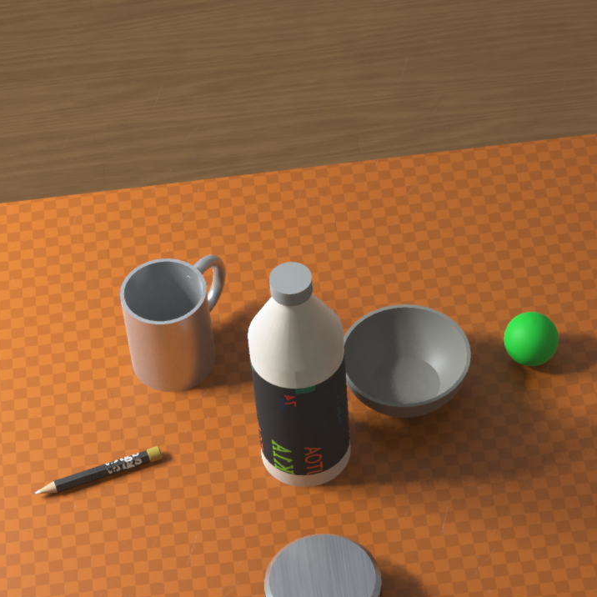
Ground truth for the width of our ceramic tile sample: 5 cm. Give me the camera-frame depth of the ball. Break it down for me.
Real size: about 4.1 cm
Opposite edges: (504, 338), (558, 338)
Size in the image = 558 - 504 = 54 px
Focal length: about 2290 px
Depth = focal length * real size / size in the image = 2290 * 4.1 / 54 = 173.9 cm
